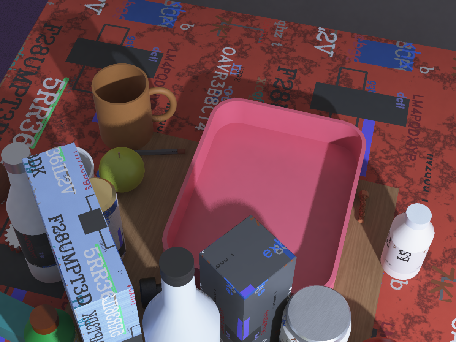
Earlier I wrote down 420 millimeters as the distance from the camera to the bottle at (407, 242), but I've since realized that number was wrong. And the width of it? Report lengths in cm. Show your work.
Distance from the camera: about 94.2 cm
Edge pixels: (388, 233), (428, 249)
Apparent size = sqrt((428 - 388)^2 + (249 - 233)^2) = 43 px
Focal length: about 770 px
Real size = distance from the camera * apparent size / focal length = 94.2 * 43 / 770 = 5.3 cm
